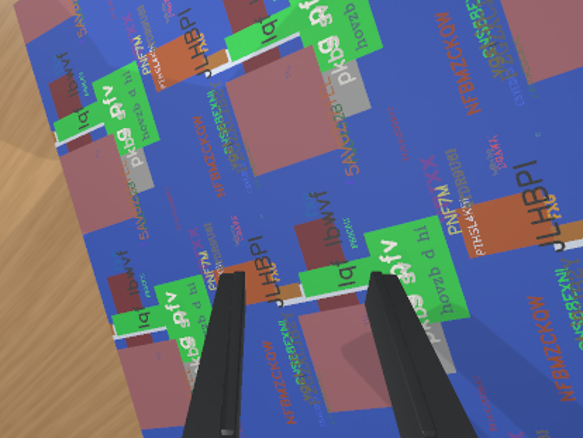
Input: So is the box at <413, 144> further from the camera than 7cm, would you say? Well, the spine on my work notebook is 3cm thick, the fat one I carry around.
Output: yes
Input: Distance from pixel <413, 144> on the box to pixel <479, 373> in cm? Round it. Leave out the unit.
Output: 6
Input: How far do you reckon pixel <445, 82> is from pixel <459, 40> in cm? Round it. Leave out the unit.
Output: 1
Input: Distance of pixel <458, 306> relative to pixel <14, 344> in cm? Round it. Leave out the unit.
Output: 20
